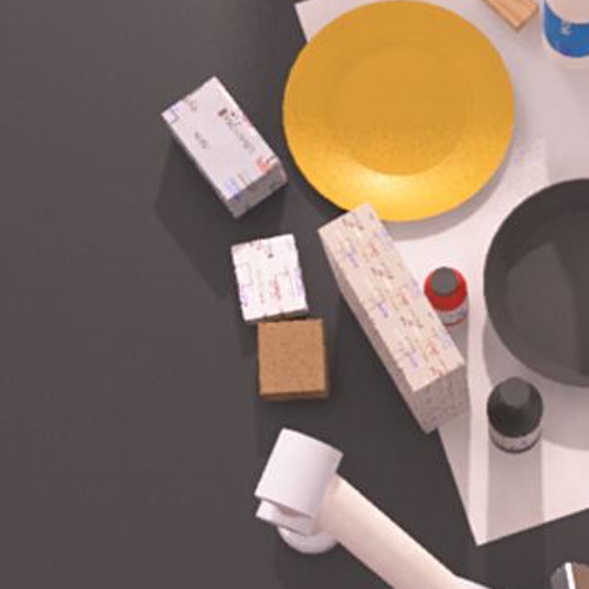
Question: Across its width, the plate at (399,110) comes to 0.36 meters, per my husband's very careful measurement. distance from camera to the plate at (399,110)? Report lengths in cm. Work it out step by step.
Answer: Real size ≈ 36.0 cm (your figure)
Edges: (283, 110), (513, 110)
Size in pixels = 513 - 283 = 230 px
Focal length ≈ 1990 px
Distance = focal length * real size / size in pixels = 1990 * 36.0 / 230 = 311.5 cm
